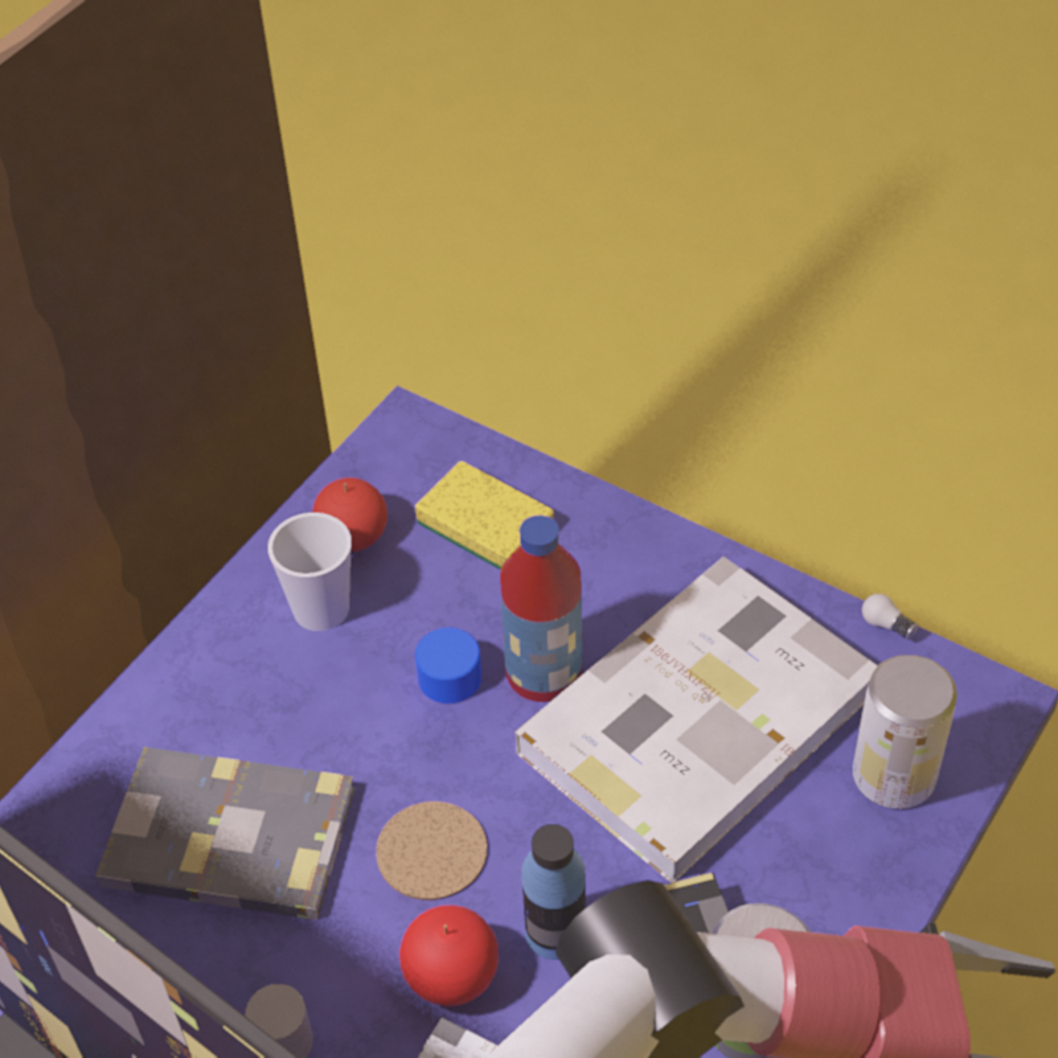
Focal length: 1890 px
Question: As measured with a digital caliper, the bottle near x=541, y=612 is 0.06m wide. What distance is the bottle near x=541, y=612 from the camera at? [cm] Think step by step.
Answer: Real size ≈ 6.0 cm (your figure)
Endpoints: (501, 608), (581, 608)
Apparent size = 581 - 501 = 80 px
Distance from the camera = focal length × real size / apparent size = 1890 × 6.0 / 80 = 141.8 cm
